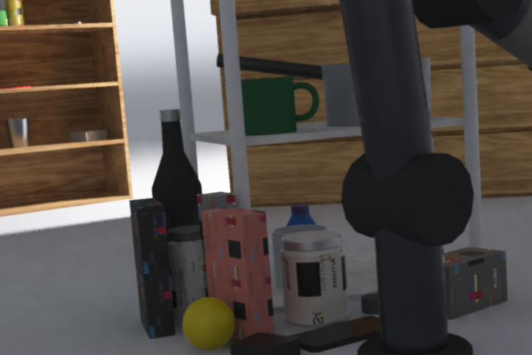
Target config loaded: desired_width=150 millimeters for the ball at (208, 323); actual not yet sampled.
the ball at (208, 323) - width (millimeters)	65
